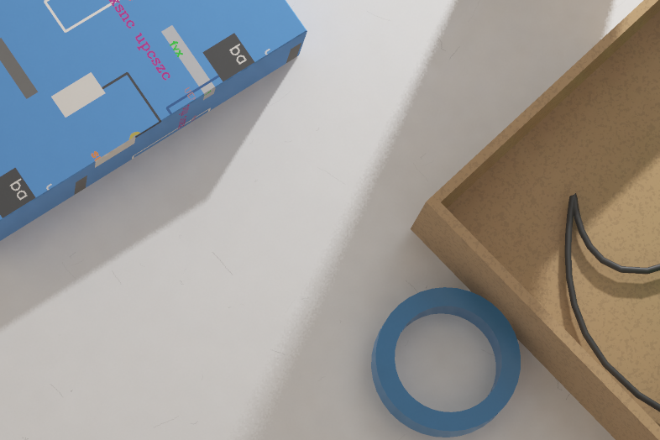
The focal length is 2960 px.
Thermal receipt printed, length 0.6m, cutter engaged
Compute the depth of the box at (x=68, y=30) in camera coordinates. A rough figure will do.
Roughly 2.1m from the viewpoint.
